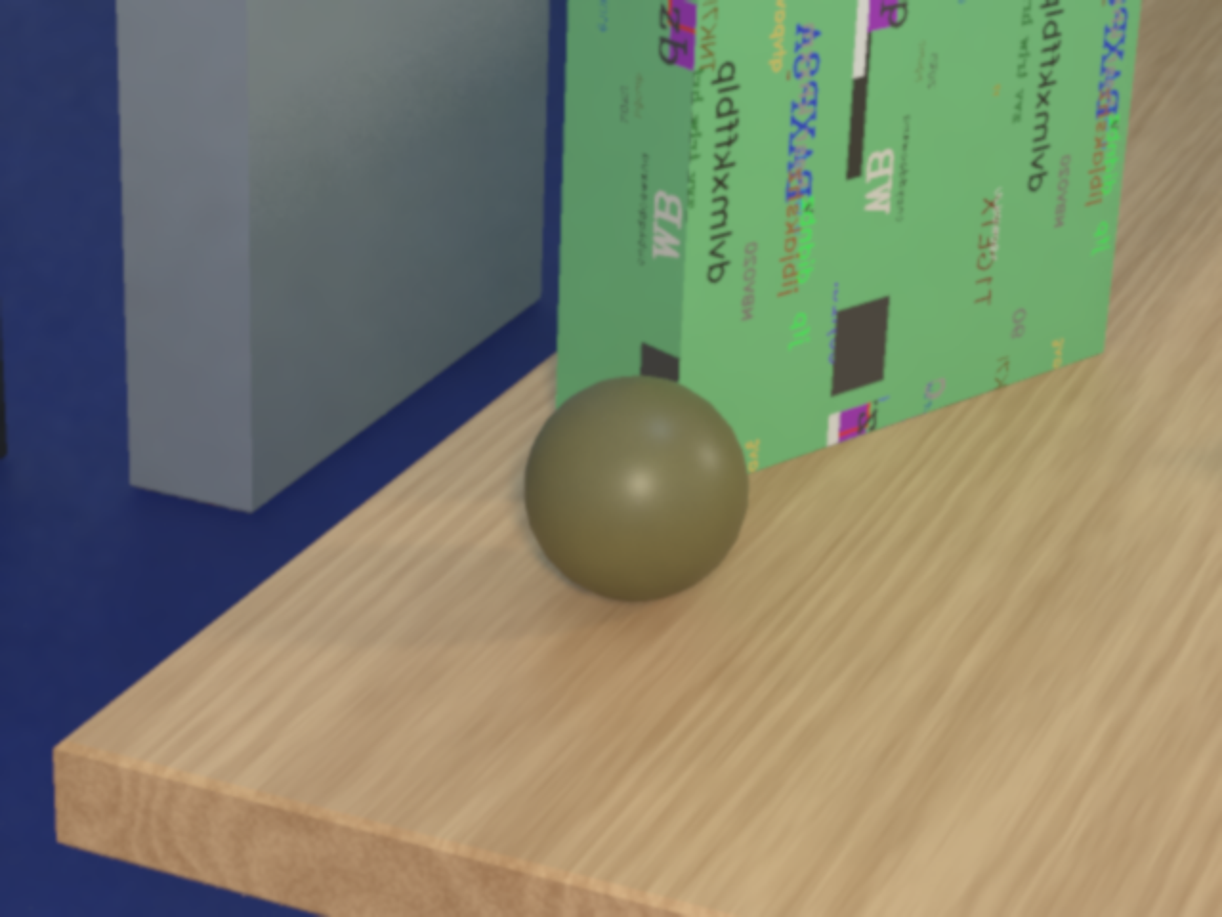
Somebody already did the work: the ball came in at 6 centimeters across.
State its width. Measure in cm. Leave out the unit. 6
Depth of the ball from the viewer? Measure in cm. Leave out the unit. 81.7
